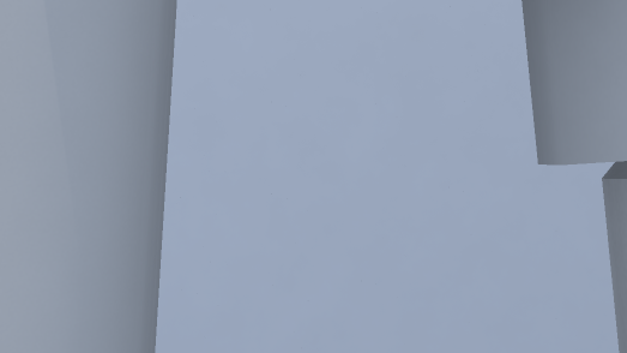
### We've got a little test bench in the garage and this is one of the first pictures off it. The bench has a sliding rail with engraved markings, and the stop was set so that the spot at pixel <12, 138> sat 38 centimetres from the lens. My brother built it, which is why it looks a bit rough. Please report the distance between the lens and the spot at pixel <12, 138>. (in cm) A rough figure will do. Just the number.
38

